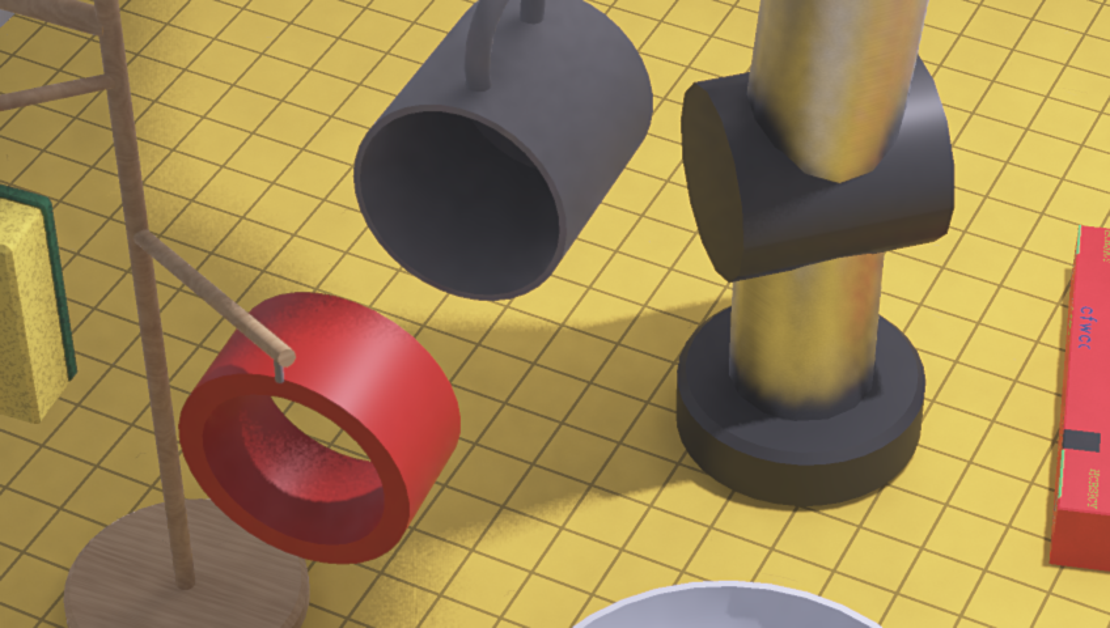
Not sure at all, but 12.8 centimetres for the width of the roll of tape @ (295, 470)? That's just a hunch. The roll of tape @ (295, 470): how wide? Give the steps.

Depth ≈ 112.2 cm
Opposite edges: (213, 361), (428, 492)
Size in the image = √((428 − 213)² + (492 − 361)²) = 252 px
Focal length ≈ 3000 px
Physical size = depth × size in the image / focal length = 112.2 × 252 / 3000 = 9.4 cm
